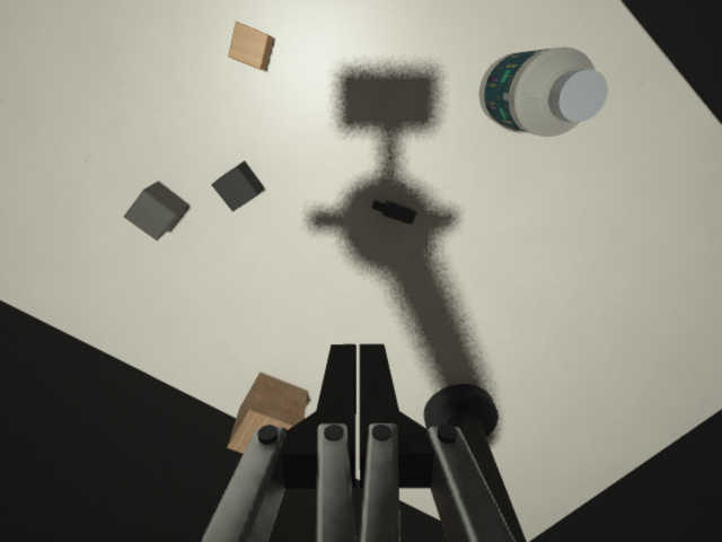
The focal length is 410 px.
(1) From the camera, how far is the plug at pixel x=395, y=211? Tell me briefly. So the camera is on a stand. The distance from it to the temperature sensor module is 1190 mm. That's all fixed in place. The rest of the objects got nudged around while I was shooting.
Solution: Estimated at 392 mm.
